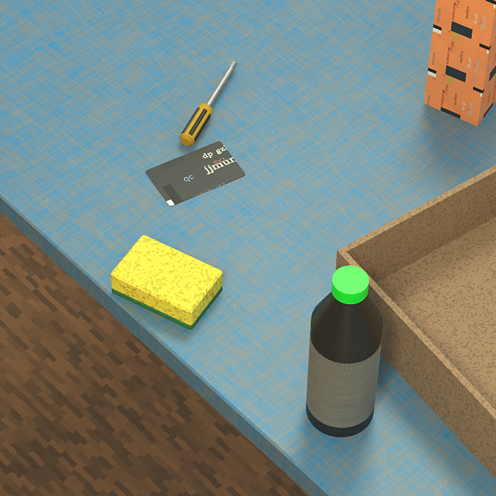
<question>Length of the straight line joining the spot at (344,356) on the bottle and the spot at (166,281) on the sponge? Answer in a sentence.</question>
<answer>They're about 0.23 metres apart.</answer>
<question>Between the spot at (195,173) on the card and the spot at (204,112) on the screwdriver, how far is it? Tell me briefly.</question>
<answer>Close to 0.07 metres.</answer>
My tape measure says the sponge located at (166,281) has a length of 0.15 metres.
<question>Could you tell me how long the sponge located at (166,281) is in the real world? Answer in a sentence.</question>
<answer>I'll go with the given 0.15 metres.</answer>
